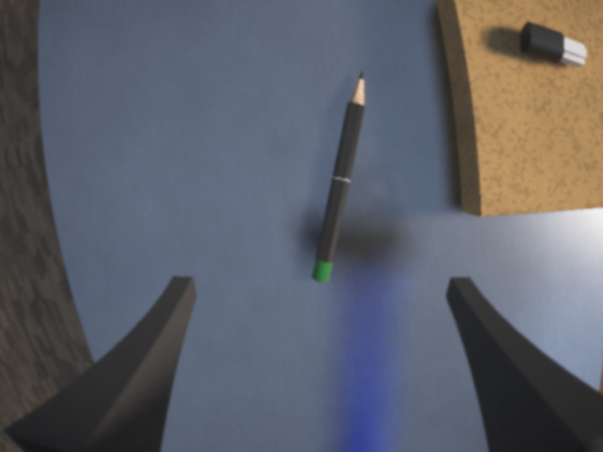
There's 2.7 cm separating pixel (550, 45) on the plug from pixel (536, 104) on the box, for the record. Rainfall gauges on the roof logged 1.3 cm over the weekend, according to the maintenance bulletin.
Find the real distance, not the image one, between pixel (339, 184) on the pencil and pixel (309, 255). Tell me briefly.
3.9 cm

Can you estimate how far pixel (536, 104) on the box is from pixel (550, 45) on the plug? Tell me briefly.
Using the given value, 2.7 cm.

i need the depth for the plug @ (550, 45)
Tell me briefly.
It's 11.6 cm away.

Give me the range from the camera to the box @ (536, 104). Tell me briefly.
The depth is 13.1 cm.

